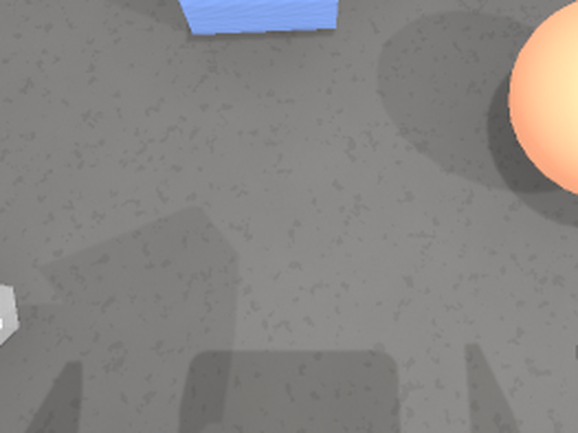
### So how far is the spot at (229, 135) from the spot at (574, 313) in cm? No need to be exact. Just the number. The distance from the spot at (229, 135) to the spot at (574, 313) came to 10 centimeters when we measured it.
10

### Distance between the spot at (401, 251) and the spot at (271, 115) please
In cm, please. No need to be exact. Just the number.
5

